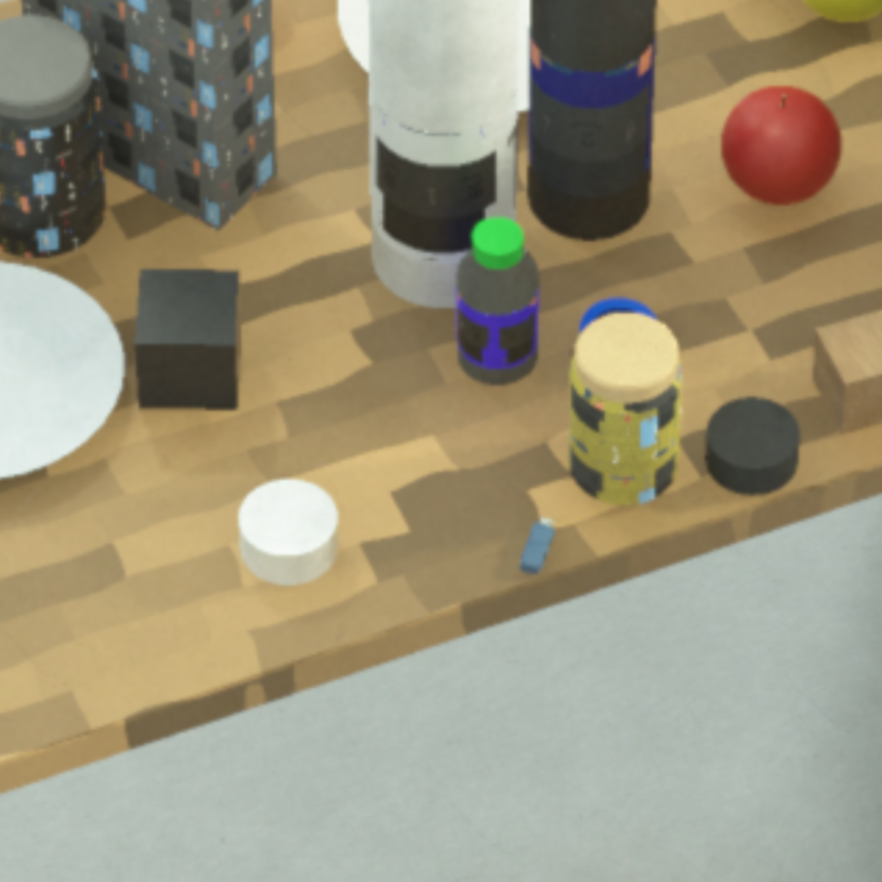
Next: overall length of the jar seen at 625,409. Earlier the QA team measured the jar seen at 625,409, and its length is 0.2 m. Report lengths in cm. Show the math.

Actual size = 20.0 cm, as given
There's nothing to calculate: the length is 20.0 cm.
